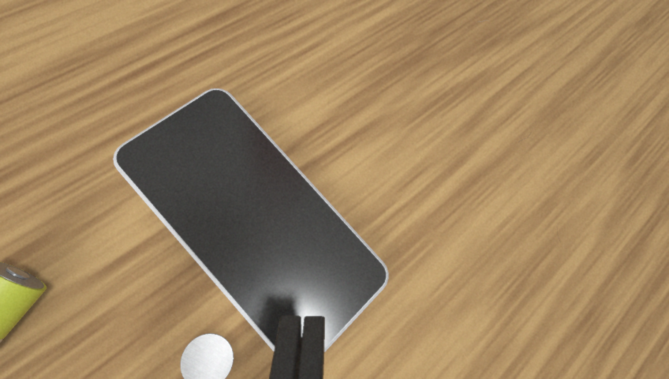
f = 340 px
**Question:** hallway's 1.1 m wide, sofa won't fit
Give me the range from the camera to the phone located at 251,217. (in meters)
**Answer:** 0.186 m

